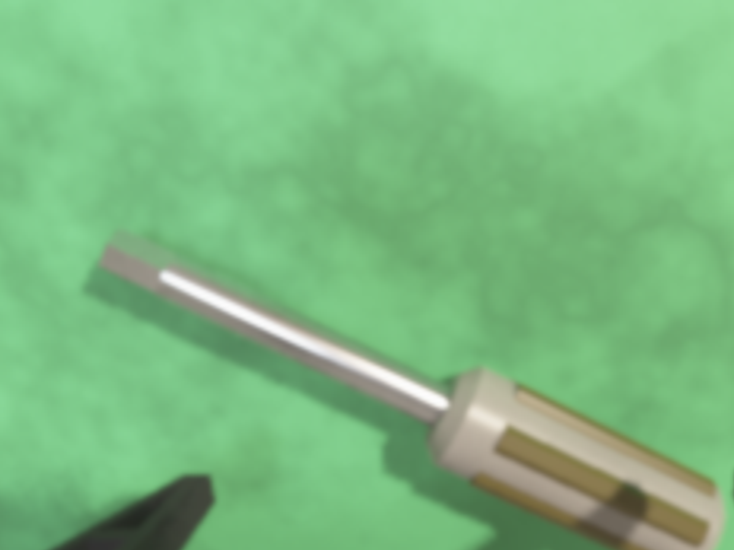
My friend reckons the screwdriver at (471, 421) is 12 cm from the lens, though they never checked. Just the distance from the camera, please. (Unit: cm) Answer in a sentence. That's 13.6 centimetres.
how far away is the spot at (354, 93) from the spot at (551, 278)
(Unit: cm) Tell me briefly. Estimated: 4.7 centimetres.
